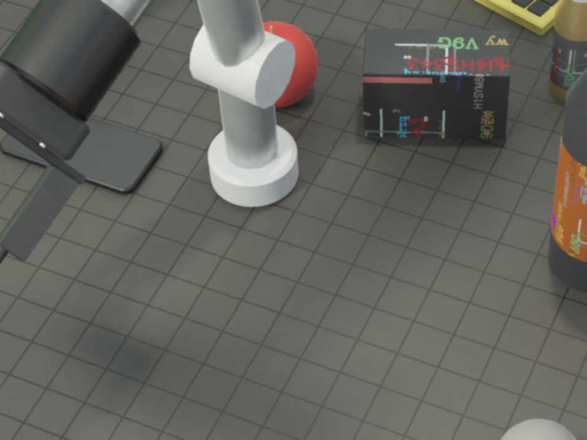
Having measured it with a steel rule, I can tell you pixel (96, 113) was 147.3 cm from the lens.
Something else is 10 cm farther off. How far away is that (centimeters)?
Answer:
157.3 cm
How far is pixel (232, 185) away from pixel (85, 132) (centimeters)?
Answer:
33.9 cm
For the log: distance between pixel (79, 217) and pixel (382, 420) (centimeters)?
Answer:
34.2 cm
